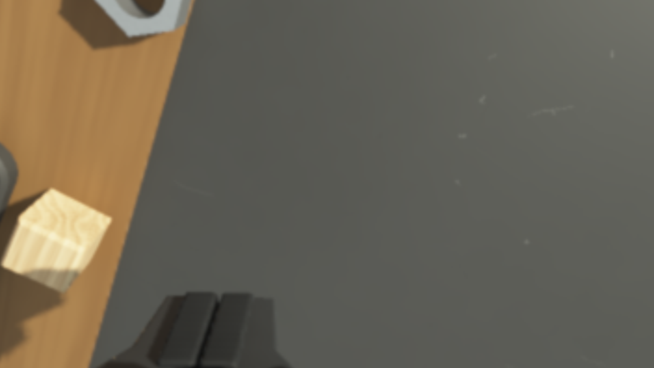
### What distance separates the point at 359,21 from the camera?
Roughly 5.2 inches

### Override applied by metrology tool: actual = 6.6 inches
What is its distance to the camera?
6.6 inches

